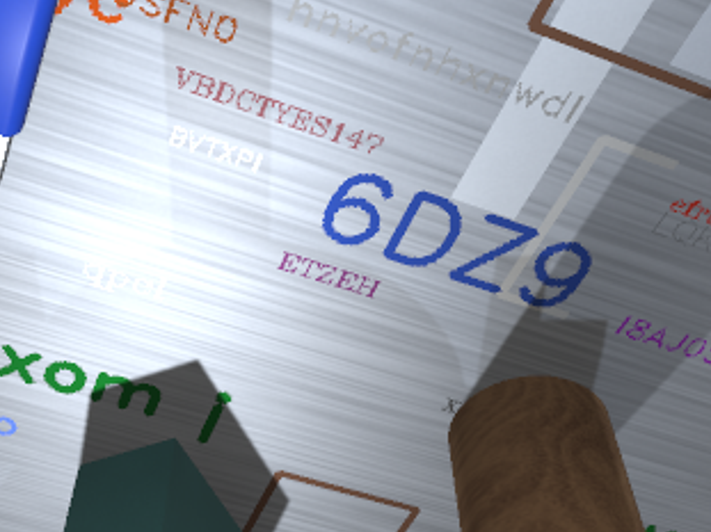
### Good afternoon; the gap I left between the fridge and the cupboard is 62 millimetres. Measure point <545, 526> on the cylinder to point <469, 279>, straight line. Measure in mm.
~45 millimetres

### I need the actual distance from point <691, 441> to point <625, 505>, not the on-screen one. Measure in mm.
~40 millimetres

